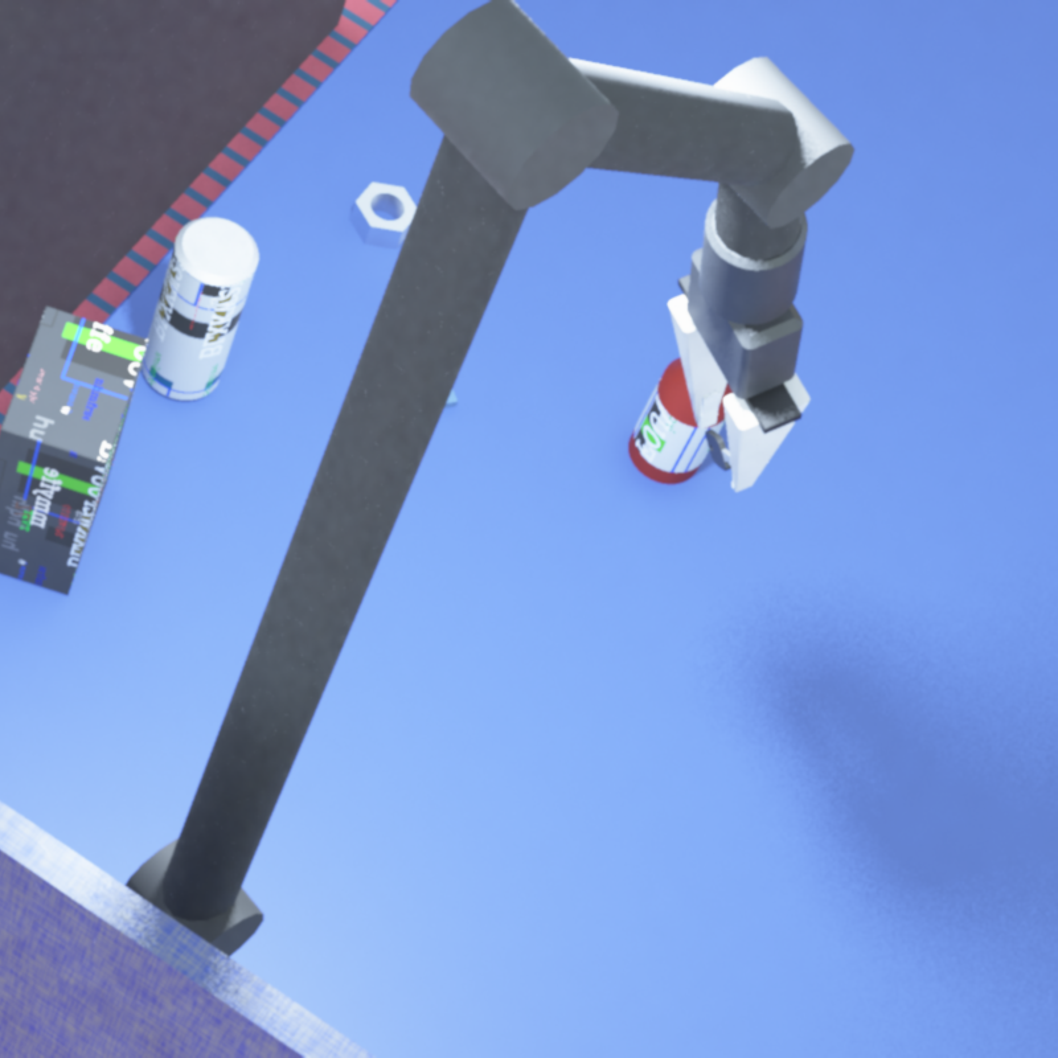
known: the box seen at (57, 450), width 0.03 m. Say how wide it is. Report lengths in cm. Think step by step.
Real size = 3.0 cm (from the question)
There's nothing to calculate: the width is 3.0 cm.
